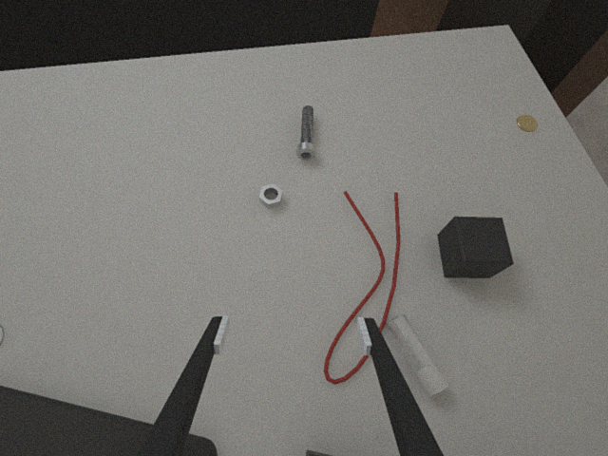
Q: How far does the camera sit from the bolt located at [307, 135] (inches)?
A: 12.2 inches
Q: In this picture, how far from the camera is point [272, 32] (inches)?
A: 29.3 inches
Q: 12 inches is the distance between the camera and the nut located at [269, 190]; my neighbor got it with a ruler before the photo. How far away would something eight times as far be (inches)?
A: 96 inches
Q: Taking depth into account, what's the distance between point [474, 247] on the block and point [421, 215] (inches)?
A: 2.3 inches
